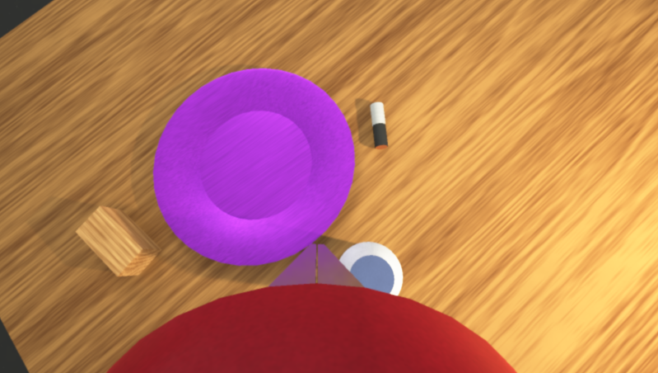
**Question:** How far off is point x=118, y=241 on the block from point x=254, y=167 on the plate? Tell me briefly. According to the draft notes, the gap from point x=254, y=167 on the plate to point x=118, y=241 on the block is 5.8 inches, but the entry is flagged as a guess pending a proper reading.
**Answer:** Somewhere around 6 inches.

